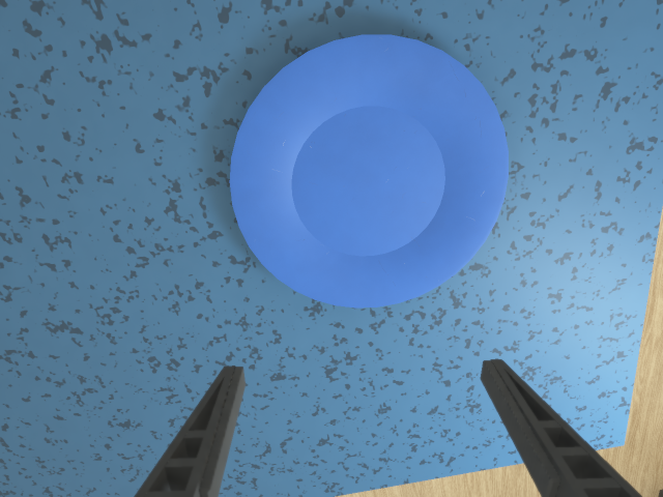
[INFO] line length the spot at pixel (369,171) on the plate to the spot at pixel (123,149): 18.6 centimetres
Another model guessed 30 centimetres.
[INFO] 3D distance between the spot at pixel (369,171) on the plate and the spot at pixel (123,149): 18.6 centimetres
